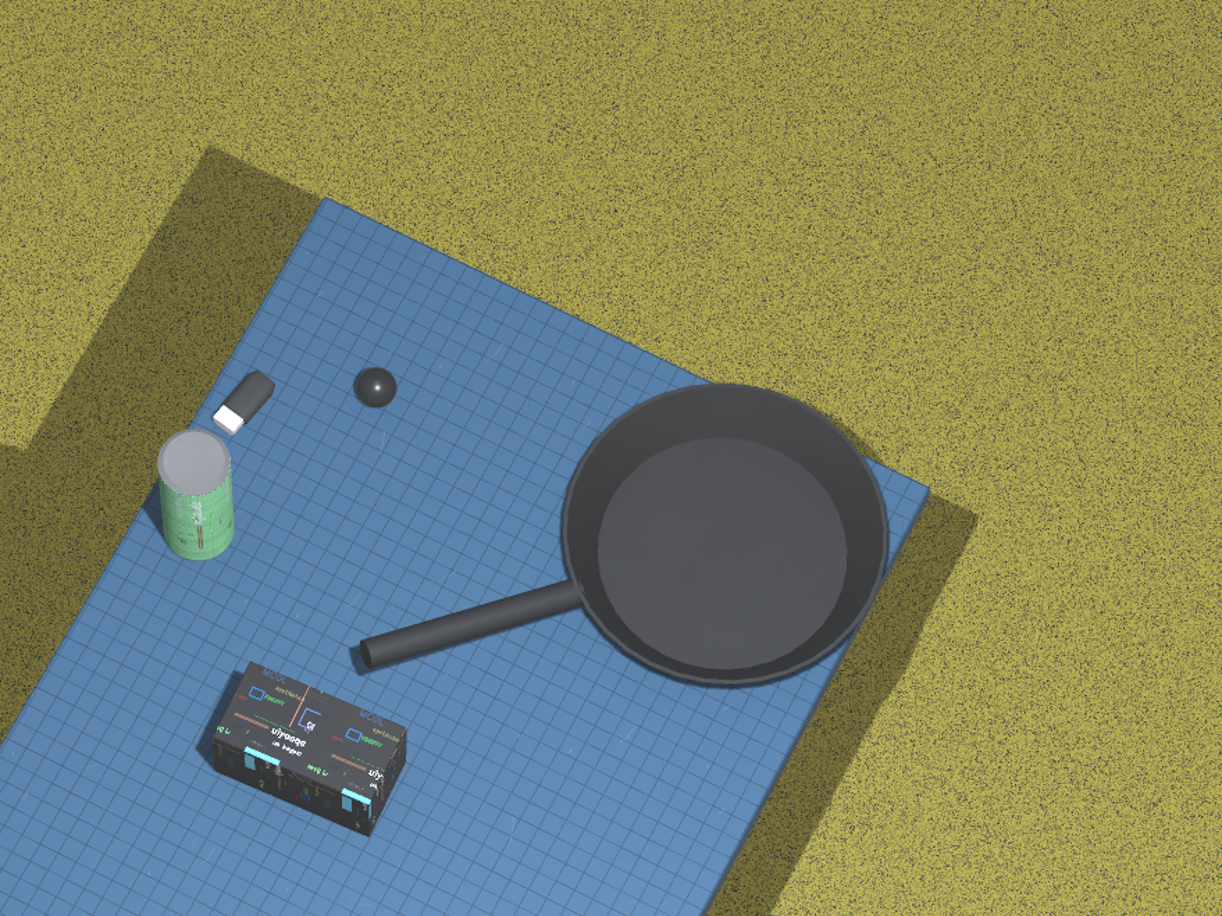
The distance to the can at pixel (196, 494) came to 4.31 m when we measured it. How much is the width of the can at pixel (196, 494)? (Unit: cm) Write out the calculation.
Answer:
Depth = 431.0 cm, as given
Edge pixels: (160, 497), (230, 491)
Apparent size = sqrt((230 - 160)**2 + (497 - 491)**2) = 70 px
Focal length ~ 6250 px
Real size = depth * apparent size / focal length = 431.0 * 70 / 6250 = 4.8 cm
